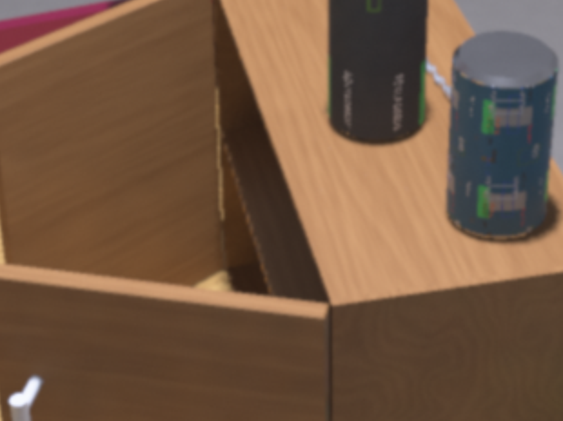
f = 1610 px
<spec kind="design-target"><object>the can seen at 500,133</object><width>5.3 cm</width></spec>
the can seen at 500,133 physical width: 6.3 cm
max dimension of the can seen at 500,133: 13.4 cm
